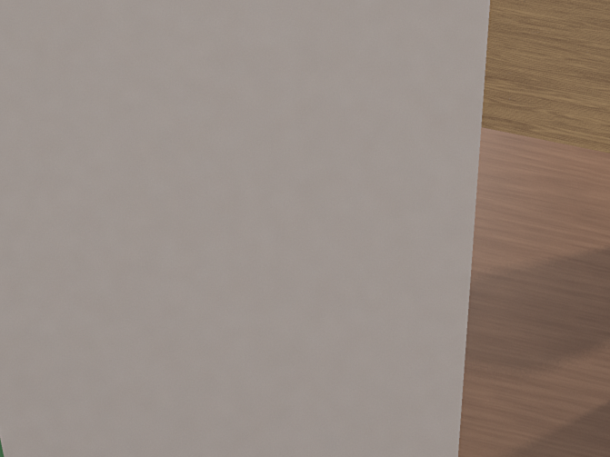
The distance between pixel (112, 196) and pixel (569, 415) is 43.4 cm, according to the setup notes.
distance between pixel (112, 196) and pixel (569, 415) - 43.4 cm.
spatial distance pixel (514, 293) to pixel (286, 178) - 46.5 cm.
